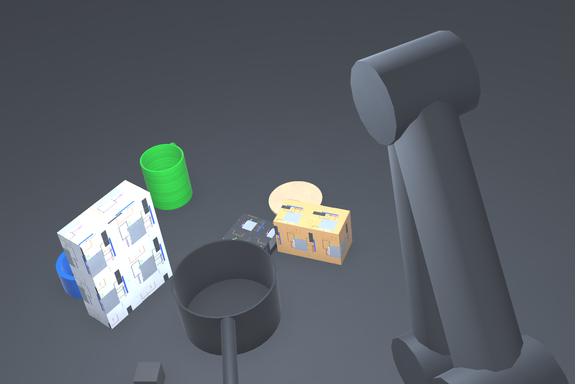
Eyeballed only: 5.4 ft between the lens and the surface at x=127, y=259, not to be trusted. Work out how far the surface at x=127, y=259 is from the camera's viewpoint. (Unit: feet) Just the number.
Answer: 4.6
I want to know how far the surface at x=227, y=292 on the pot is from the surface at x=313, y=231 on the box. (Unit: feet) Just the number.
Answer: 0.6
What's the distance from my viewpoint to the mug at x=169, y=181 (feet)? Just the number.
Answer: 5.2
